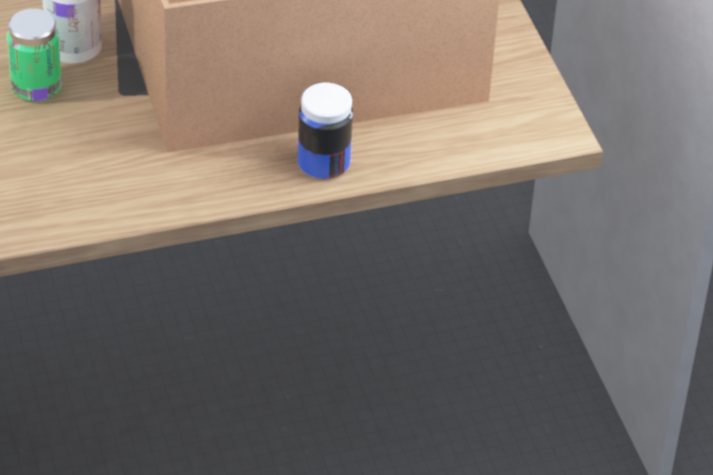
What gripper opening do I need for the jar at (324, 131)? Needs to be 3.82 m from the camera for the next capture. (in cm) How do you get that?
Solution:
Distance ≈ 274.1 cm
Edge pixels: (298, 129), (351, 131)
Size in pixels = sqrt((351 - 298)^2 + (131 - 129)^2) = 53 px
Focal length ≈ 2380 px
Physical size = distance * size in pixels / focal length = 274.1 * 53 / 2380 = 6.1 cm
